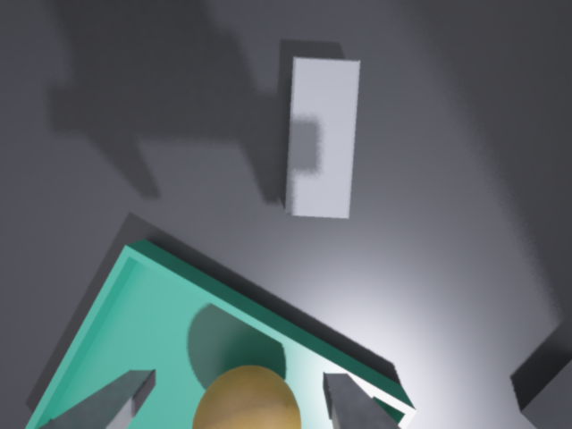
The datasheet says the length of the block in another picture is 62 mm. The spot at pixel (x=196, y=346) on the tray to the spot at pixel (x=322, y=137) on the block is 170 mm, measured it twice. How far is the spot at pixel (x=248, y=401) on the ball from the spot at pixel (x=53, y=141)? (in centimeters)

21.4

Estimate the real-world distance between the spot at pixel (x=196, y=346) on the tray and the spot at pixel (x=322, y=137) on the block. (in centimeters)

17

